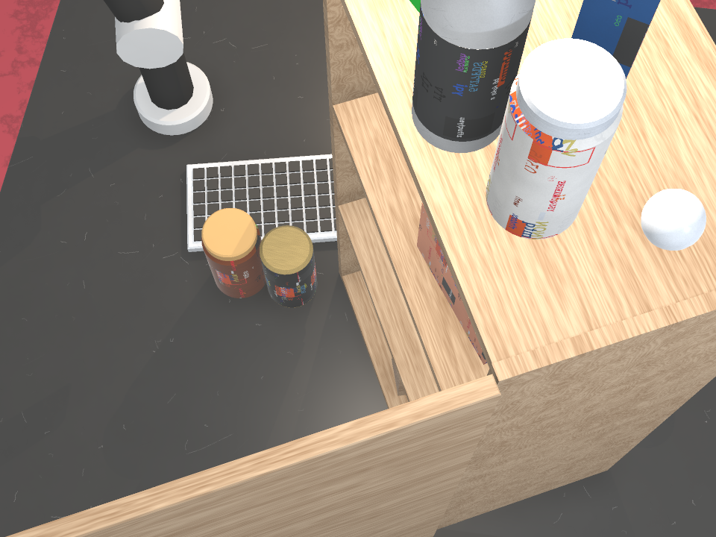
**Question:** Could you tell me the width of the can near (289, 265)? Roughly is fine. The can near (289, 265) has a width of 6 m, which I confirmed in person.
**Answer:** 6 m can't be right. It looks like about 6 cm.

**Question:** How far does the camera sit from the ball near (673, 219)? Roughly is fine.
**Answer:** 59 cm

